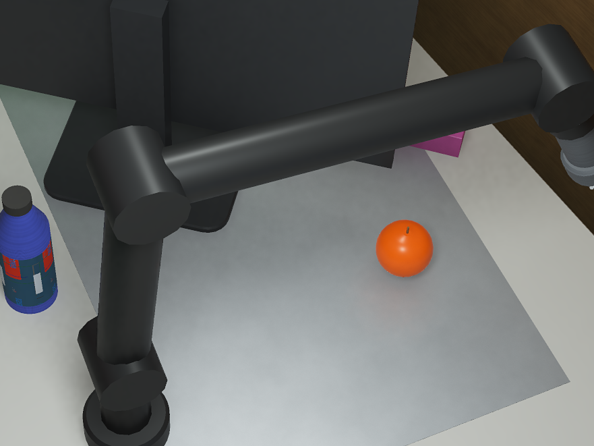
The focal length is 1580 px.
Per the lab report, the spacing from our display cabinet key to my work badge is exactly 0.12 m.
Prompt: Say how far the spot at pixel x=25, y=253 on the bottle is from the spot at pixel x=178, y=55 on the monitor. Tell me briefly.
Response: Roughly 0.27 m in a straight line.

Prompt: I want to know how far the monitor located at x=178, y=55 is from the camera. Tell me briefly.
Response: 1.68 m, roughly.

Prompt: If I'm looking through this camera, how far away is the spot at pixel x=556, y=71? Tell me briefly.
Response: About 1.41 m.

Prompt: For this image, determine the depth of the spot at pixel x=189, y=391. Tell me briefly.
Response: Around 1.67 m.

